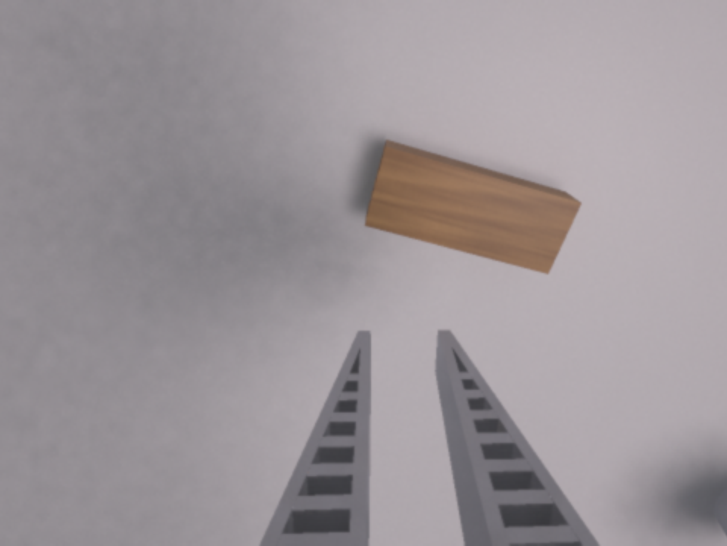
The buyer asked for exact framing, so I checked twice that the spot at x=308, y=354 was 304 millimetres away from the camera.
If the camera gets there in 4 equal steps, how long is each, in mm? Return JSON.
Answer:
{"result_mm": 76}
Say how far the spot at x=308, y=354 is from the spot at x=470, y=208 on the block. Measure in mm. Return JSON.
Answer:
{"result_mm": 148}
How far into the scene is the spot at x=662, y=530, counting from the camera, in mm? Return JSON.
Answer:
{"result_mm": 363}
